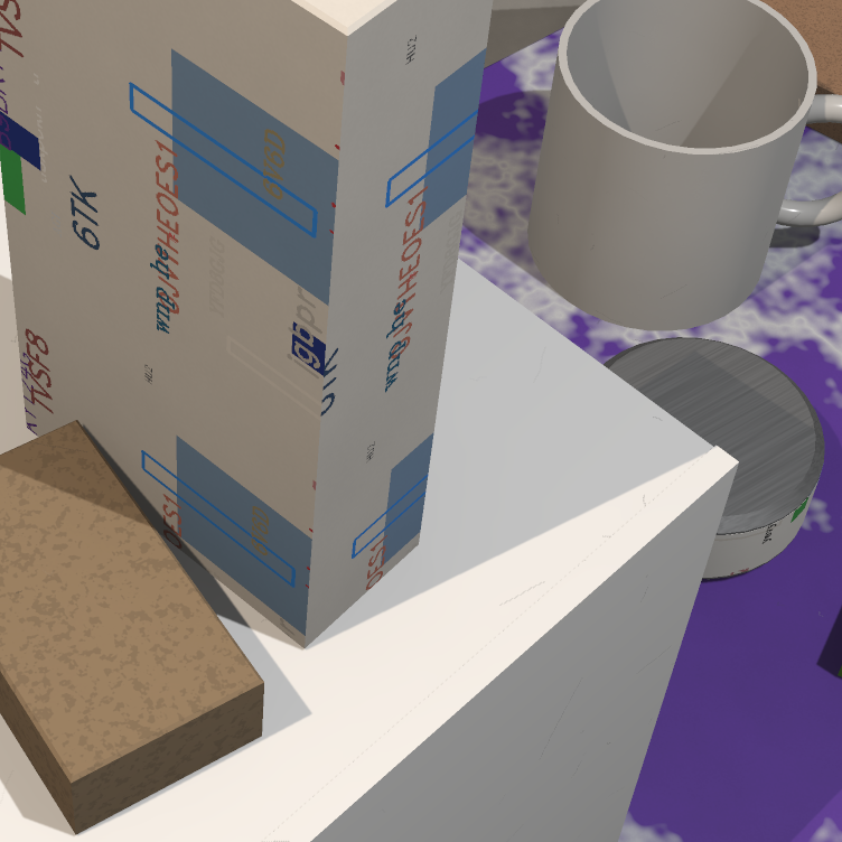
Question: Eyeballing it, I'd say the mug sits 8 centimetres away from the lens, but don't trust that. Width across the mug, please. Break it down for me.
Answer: Depth ≈ 80.9 cm
Opposite edges: (548, 283), (796, 31)
Span in the image = √((796 - 548)² + (283 - 31)²) = 354 px
Focal length ≈ 2200 px
Actual span = depth · span in the image / focal length = 80.9 · 354 / 2200 = 13.0 cm
